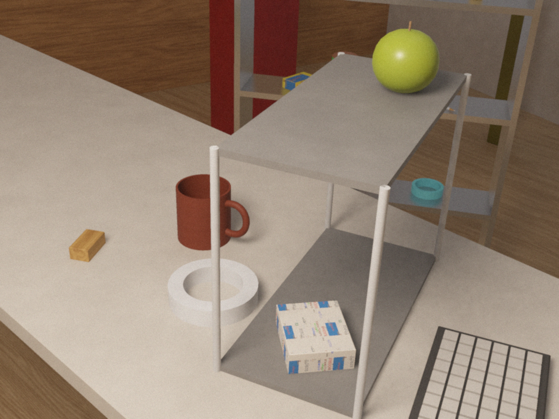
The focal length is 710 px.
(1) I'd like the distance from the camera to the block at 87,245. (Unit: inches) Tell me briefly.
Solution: Roughly 38.2 inches from the viewpoint.
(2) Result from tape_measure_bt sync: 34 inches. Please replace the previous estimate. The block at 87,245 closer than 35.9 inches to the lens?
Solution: Yes.
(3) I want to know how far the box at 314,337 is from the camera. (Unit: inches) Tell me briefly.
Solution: The depth is 27.8 inches.
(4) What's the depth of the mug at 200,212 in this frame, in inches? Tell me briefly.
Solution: The depth is 34.2 inches.
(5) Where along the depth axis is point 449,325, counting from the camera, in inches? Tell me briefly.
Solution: 30.8 inches.
